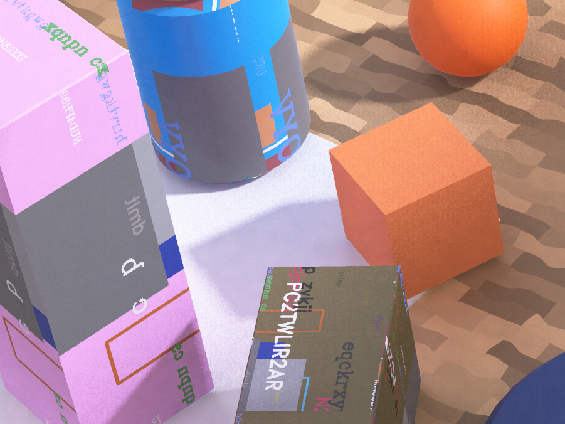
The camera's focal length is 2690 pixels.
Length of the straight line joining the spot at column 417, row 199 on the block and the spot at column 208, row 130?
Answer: approx 13.1cm
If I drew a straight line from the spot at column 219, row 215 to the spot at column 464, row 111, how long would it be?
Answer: The distance is about 13.5cm.
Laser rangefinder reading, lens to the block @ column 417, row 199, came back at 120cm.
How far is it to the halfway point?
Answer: It works out to 60cm.
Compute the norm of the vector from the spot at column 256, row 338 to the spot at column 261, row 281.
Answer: 13.3cm
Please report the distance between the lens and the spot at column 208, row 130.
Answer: The camera is 128.2cm from the spot at column 208, row 130.
